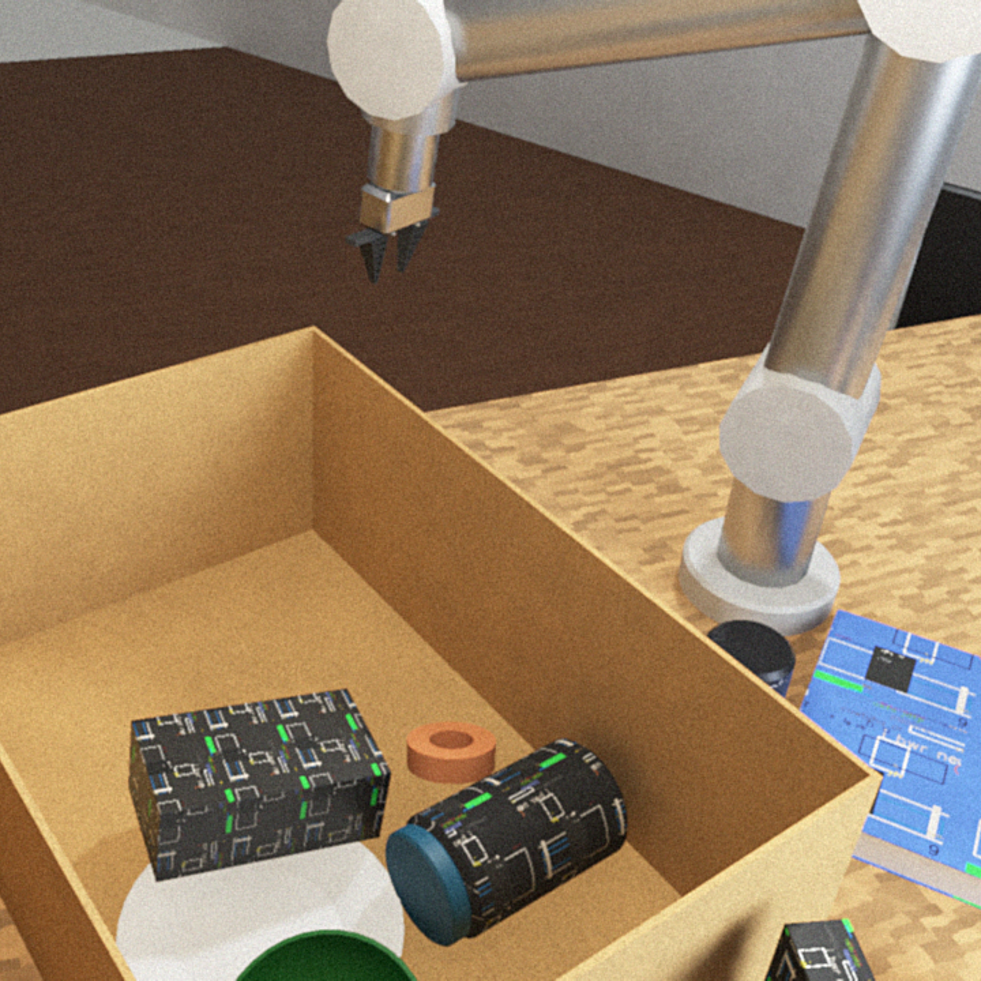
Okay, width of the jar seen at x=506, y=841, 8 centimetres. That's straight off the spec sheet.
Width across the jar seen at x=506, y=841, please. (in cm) 8 centimetres
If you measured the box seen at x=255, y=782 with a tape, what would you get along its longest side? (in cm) 17 centimetres
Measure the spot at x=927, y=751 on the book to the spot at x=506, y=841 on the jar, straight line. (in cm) 36 centimetres
